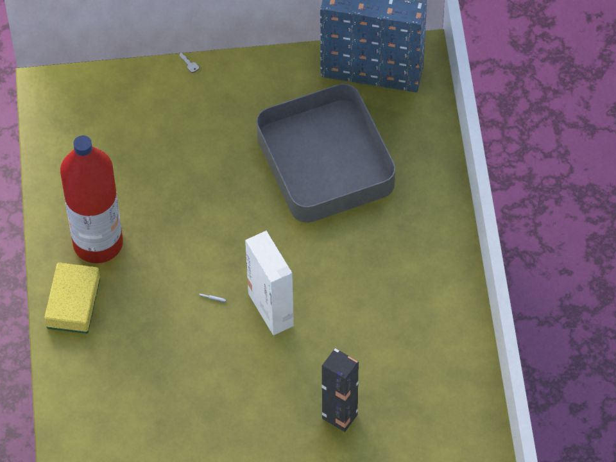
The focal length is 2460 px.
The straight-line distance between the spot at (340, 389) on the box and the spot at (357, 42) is 0.71 m.
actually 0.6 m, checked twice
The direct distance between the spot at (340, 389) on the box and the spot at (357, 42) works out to 0.6 m.
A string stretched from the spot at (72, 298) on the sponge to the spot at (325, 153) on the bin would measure 0.46 m.
